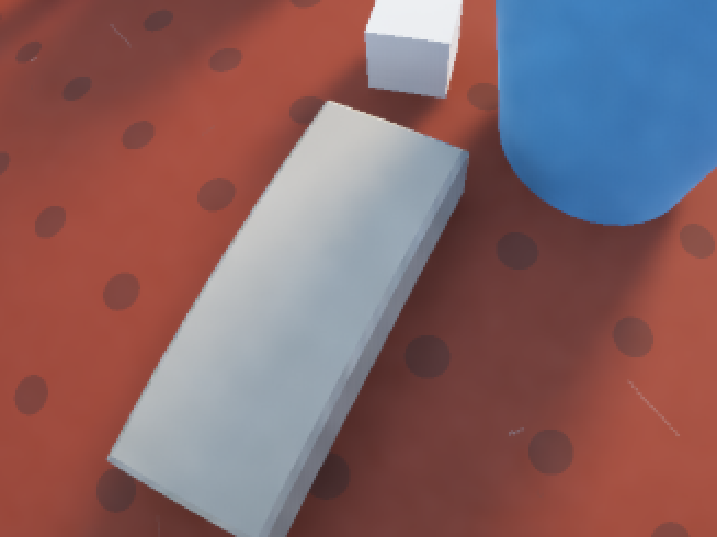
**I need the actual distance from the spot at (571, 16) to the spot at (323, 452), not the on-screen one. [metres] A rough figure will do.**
Approximately 0.09 m

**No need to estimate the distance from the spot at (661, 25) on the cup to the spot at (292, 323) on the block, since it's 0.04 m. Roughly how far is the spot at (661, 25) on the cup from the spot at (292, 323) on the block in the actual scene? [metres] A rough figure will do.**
0.04 m

